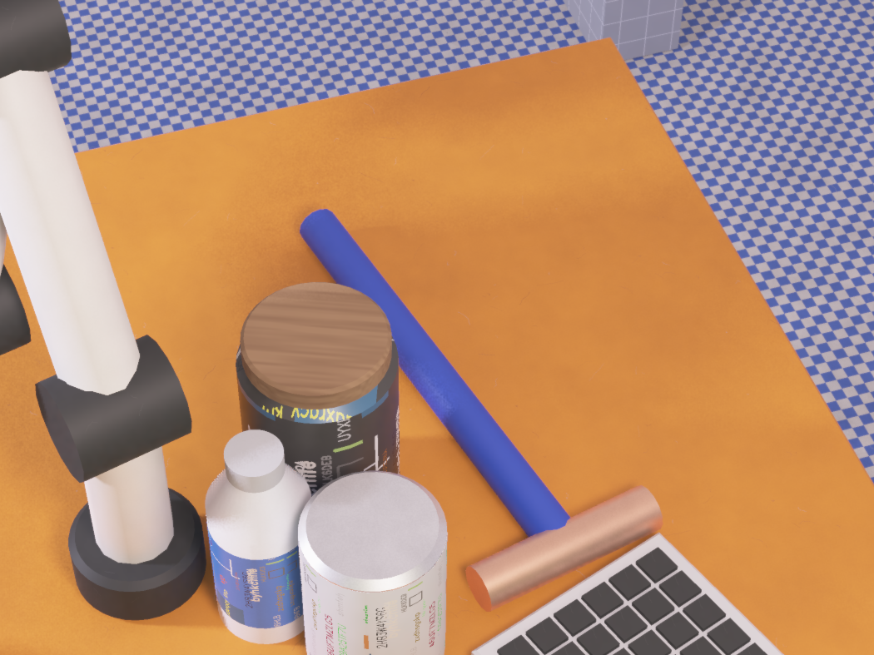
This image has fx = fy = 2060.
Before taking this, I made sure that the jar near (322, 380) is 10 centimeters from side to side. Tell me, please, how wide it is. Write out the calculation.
Physical size ≈ 10.0 cm (given)
So the width is 10.0 cm.
